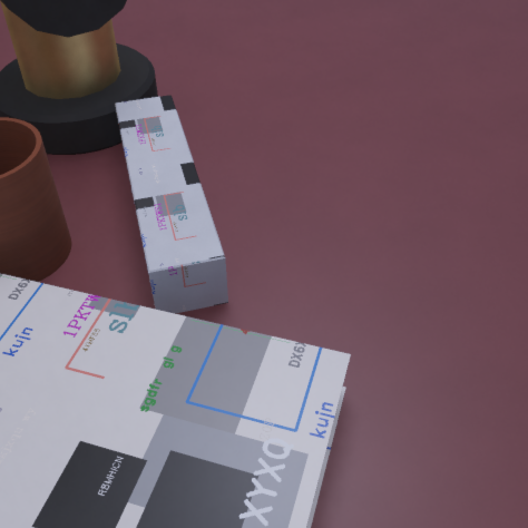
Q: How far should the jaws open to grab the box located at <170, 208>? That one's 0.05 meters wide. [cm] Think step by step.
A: Physical size ≈ 5.0 cm (as stated)
No estimate is needed, so the answer is 5.0 cm.
